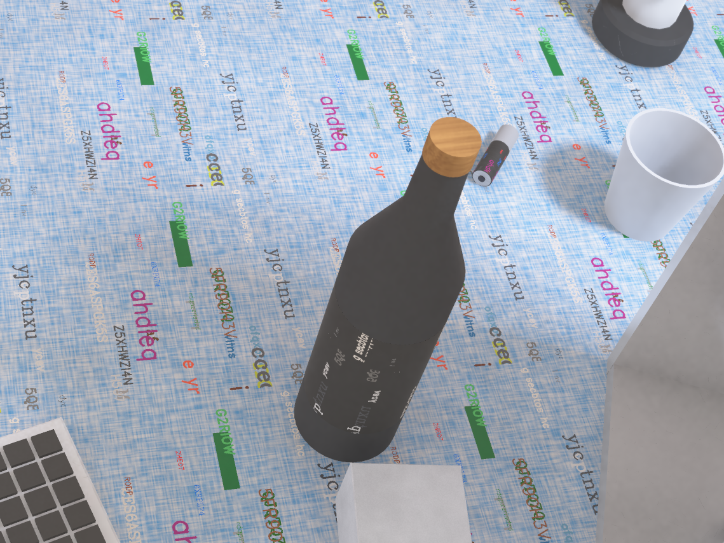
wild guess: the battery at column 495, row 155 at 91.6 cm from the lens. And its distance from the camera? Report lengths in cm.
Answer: Around 116.1 cm
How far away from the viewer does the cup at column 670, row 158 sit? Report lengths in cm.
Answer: Around 116.8 cm
